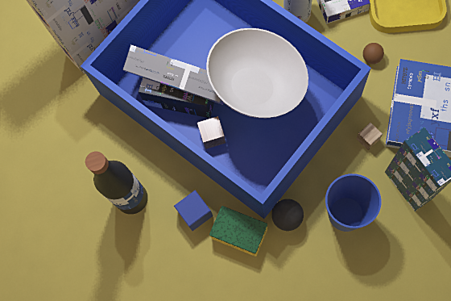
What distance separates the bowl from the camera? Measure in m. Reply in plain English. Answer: The camera sees the bowl at a depth of 1.069 m.
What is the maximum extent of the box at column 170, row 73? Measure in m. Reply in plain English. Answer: The overall length of the box at column 170, row 73 works out to 0.159 m.
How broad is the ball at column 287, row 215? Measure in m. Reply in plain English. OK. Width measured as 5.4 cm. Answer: Width-wise, the ball at column 287, row 215 comes in at 0.054 m.
